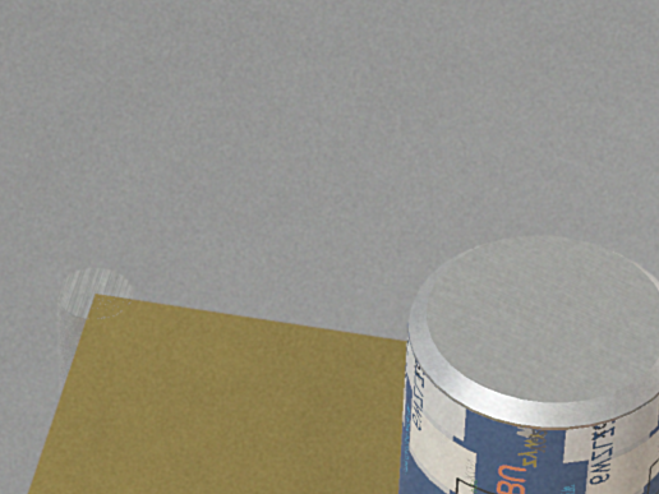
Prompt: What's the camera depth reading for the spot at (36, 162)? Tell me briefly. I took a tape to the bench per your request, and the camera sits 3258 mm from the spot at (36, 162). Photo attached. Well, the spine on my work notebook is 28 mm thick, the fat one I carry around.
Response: The distance between the lens and the spot at (36, 162) is 3258 mm.

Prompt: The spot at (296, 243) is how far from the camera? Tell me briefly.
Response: The distance between the lens and the spot at (296, 243) is 3203 mm.

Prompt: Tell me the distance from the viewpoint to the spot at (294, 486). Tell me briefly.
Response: The depth of the spot at (294, 486) is 1193 mm.

